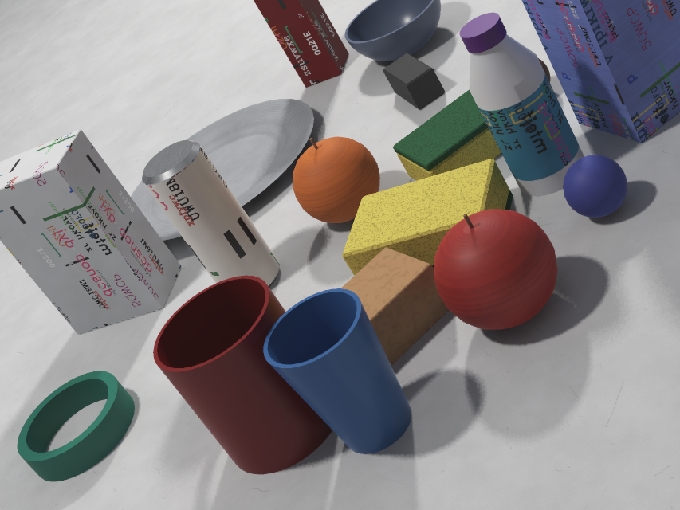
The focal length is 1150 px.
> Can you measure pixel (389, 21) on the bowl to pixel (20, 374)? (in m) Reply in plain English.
Roughly 0.517 m.
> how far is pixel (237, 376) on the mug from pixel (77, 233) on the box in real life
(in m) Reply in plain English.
Roughly 0.312 m in a straight line.
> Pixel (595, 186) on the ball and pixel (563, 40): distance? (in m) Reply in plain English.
Straight line: 0.128 m.
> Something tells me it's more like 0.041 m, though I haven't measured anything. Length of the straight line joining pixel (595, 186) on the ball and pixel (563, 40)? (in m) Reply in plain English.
It comes to 0.128 m.
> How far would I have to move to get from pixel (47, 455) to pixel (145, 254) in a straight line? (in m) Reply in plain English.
It comes to 0.211 m.
